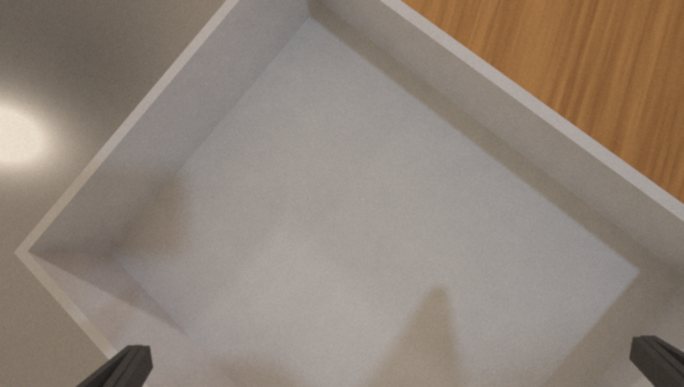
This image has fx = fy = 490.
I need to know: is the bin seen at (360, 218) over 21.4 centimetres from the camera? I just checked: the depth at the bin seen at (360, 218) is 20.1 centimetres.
no

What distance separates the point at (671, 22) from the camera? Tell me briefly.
It's 19.2 centimetres away.

